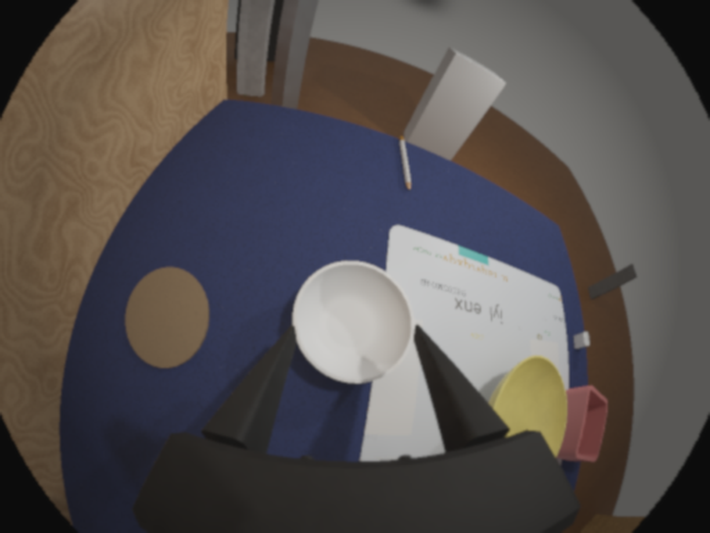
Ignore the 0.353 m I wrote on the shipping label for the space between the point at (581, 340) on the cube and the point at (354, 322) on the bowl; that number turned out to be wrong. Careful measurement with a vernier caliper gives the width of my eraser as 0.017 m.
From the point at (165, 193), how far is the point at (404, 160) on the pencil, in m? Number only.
0.364
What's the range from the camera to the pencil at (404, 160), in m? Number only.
0.364
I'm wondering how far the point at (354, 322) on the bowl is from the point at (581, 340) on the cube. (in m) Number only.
0.471
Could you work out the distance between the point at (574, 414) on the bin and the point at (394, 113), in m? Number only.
2.189
